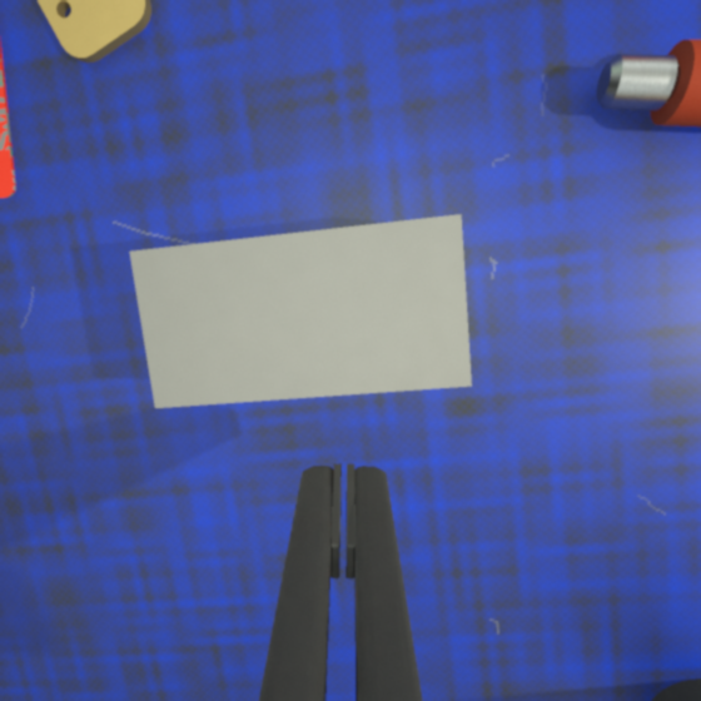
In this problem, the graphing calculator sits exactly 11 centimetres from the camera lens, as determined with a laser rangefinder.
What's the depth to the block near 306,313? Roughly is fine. 10 centimetres
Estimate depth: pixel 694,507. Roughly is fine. 12 centimetres
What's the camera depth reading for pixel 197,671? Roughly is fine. 15 centimetres
